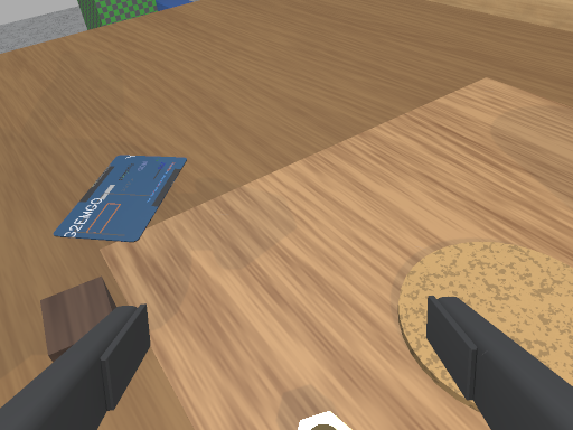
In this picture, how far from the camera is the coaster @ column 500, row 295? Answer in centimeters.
In camera coordinates, the coaster @ column 500, row 295 has a depth of 20.4 centimetres.
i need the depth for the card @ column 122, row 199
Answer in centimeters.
The distance between the lens and the card @ column 122, row 199 is 28.5 centimetres.
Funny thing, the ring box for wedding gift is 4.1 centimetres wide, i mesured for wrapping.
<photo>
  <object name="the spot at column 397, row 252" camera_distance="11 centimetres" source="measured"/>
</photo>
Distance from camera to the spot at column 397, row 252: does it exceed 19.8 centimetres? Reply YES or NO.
NO
